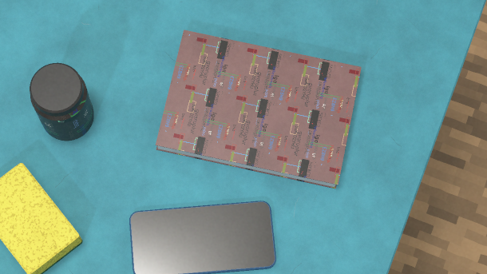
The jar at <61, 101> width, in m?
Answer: I'd put it at 0.058 m.
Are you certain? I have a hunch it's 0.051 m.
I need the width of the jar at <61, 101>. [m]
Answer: Around 0.058 m across.
